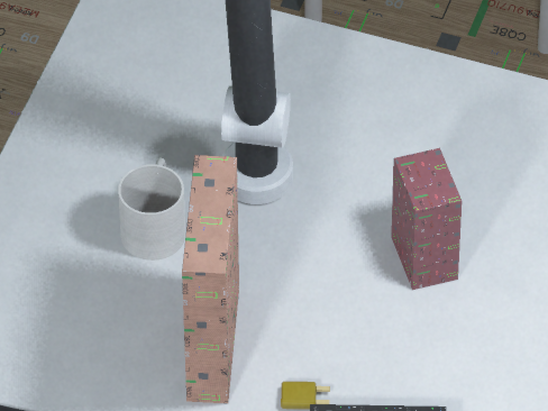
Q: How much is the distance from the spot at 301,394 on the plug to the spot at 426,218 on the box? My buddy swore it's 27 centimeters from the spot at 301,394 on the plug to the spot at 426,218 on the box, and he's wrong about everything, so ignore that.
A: 28 centimeters.
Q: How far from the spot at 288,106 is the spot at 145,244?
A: 26 centimeters.
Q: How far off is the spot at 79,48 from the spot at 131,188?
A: 32 centimeters.
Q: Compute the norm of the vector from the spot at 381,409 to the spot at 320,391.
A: 10 centimeters.
